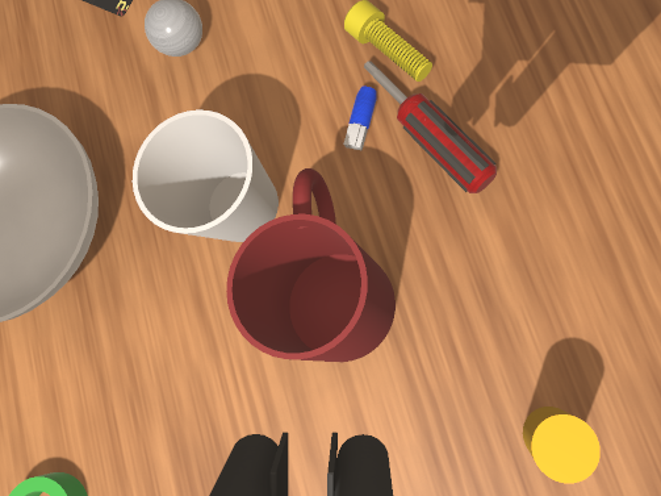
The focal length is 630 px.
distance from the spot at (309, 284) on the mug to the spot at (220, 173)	9.8 centimetres
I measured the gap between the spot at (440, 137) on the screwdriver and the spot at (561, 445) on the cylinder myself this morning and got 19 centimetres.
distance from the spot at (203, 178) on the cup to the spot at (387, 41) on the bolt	15.2 centimetres
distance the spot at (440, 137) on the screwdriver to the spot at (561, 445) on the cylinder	19 centimetres
